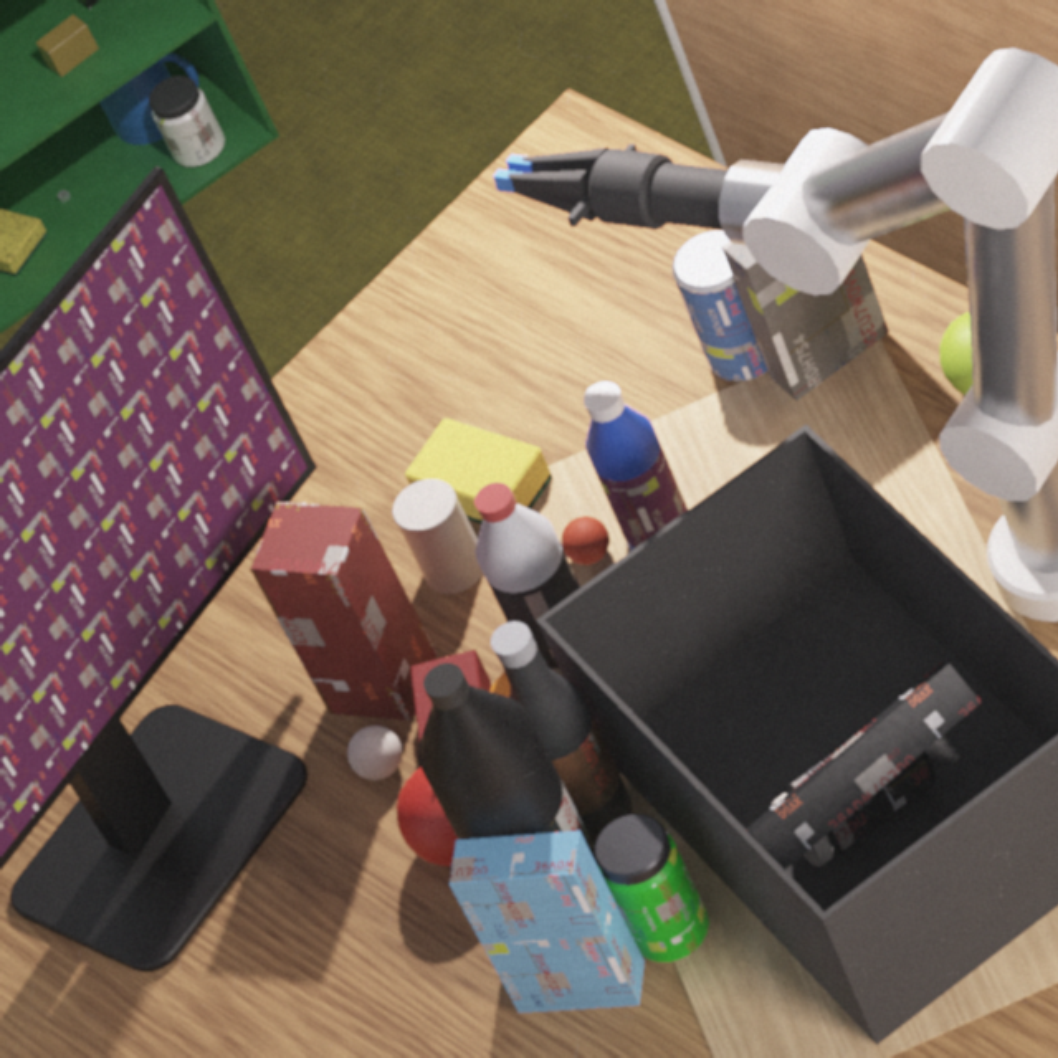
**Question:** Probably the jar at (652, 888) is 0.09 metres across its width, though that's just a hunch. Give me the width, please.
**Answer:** ~0.06 metres.

